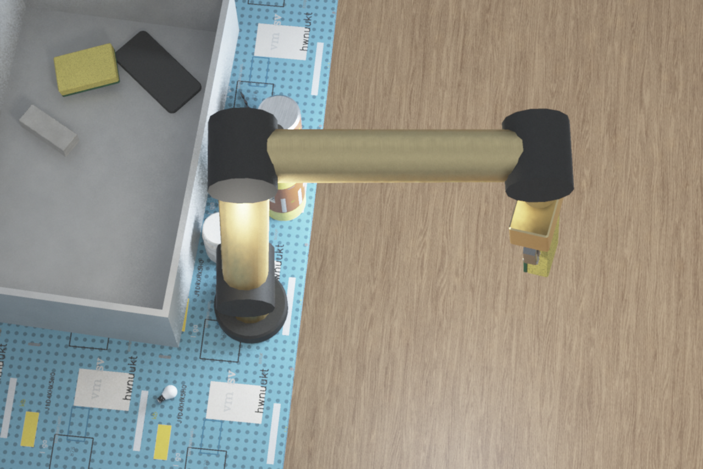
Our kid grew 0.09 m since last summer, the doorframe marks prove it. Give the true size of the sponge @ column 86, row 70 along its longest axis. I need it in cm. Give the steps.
Depth ≈ 327.2 cm
Endpoints: (56, 77), (116, 62)
Apparent size = √((116 - 56)² + (77 - 62)²) = 62 px
Focal length ≈ 1860 px
Real size = depth × apparent size / focal length = 327.2 × 62 / 1860 = 10.9 cm
